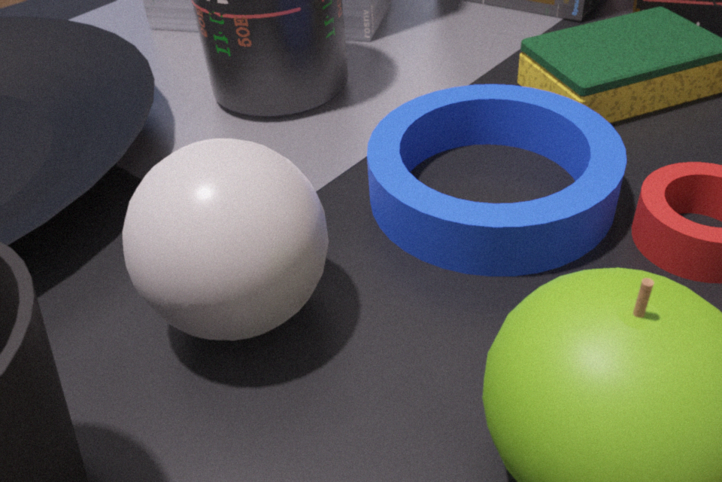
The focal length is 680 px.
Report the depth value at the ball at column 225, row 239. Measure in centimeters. 19.6 centimeters.
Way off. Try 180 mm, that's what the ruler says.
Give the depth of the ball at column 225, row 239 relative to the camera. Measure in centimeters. 18 centimeters.
